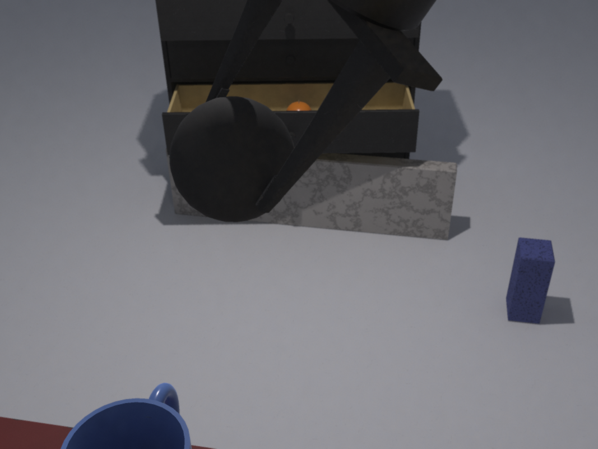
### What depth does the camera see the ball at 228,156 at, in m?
0.287 m

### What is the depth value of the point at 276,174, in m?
0.297 m

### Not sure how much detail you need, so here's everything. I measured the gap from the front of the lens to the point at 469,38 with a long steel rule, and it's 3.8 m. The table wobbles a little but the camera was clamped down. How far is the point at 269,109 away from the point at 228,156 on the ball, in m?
0.037 m

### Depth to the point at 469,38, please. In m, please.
3.8 m

